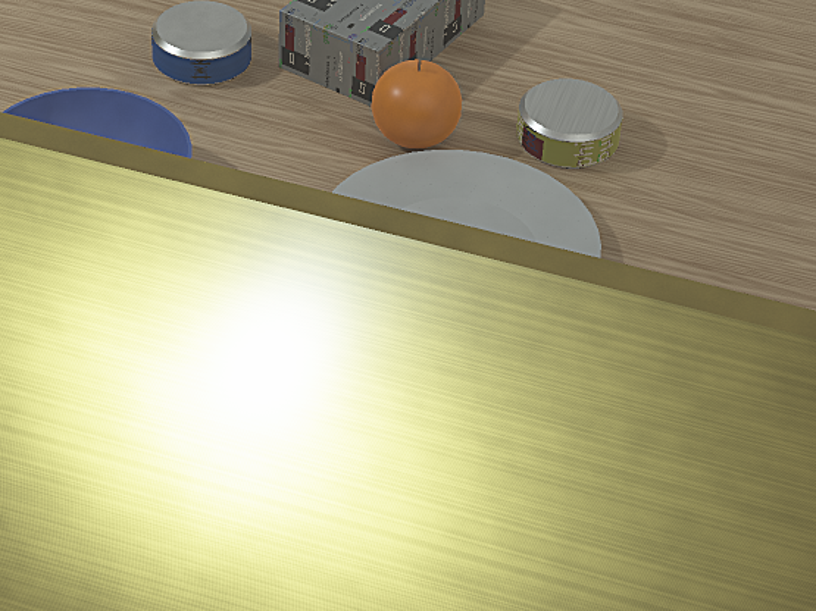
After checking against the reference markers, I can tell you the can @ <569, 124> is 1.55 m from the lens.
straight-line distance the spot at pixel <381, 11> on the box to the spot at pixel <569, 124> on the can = 0.16 m
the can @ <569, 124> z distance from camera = 1.55 m
